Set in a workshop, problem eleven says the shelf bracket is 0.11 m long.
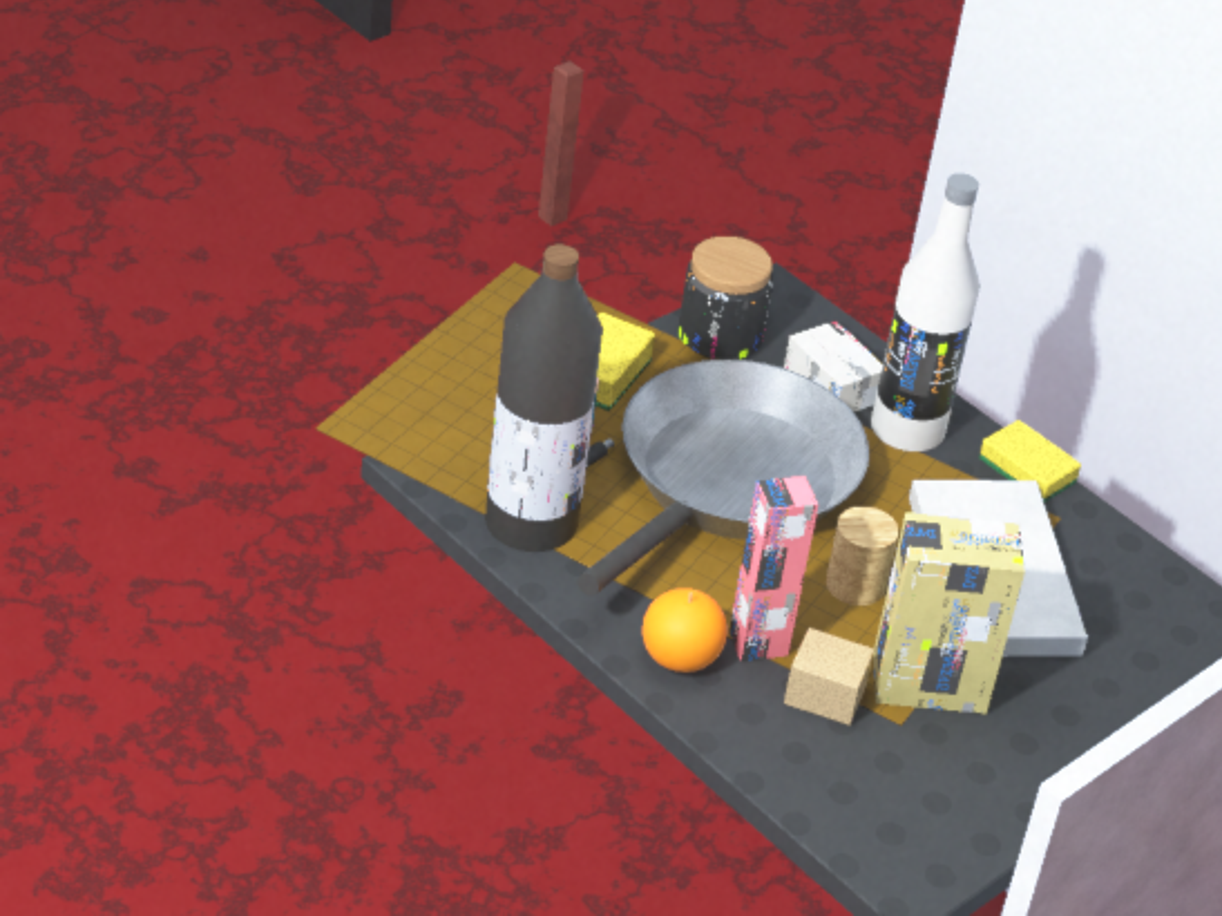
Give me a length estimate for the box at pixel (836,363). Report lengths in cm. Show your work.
Depth ≈ 267.2 cm
Edge pixels: (796, 336), (877, 387)
Size in the image = √((877 - 796)² + (387 - 336)²) = 96 px
Focal length ≈ 2650 px
Actual size = depth × size in the image / focal length = 267.2 × 96 / 2650 = 9.7 cm
